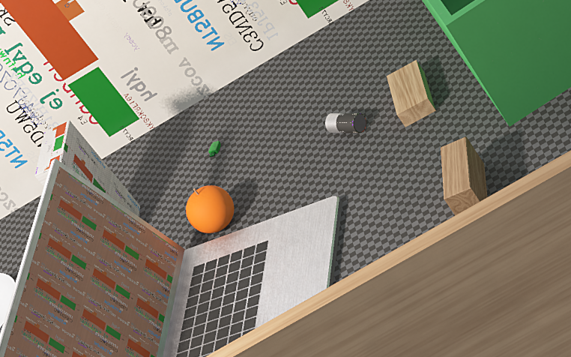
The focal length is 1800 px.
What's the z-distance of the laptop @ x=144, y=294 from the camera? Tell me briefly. About 2.24 m.
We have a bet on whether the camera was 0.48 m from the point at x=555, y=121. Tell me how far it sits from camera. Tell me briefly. I'd say 2.14 m.
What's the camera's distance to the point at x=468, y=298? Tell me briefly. Roughly 1.61 m.
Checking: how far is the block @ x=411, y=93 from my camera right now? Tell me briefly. 2.3 m or so.
